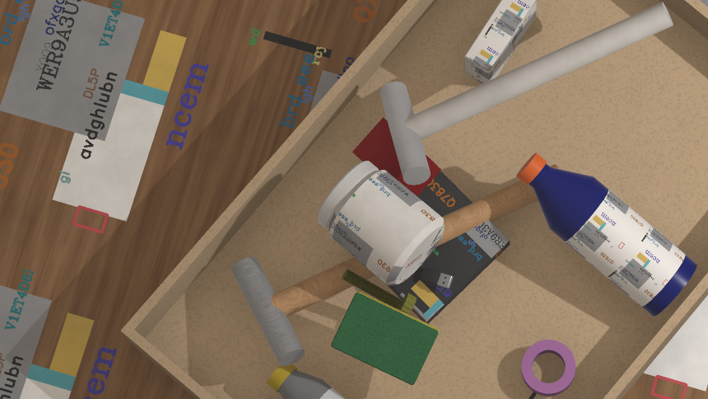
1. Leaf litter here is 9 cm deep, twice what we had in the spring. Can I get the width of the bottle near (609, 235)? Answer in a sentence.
The width of the bottle near (609, 235) is 6 cm.
